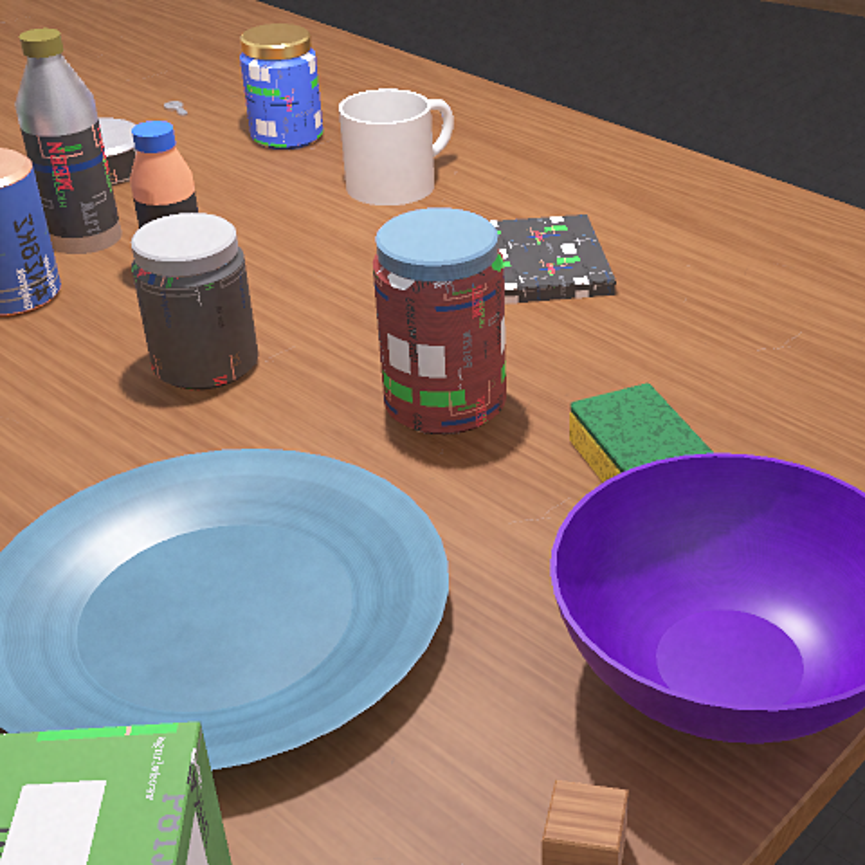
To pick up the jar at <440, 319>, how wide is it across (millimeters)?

I'd put it at 82 millimetres.

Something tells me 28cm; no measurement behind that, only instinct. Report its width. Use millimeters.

Roughly 82 millimetres.

